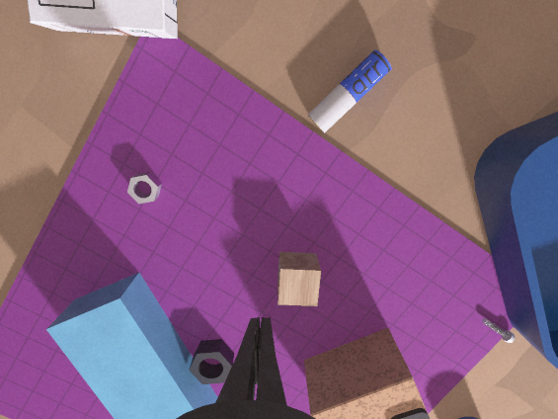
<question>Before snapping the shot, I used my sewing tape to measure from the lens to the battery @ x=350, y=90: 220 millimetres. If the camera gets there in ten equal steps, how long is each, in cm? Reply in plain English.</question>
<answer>Going by the figure you gave, it's 2.2 cm.</answer>
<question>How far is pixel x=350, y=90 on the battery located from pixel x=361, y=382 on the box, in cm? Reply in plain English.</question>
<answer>19.7 cm</answer>
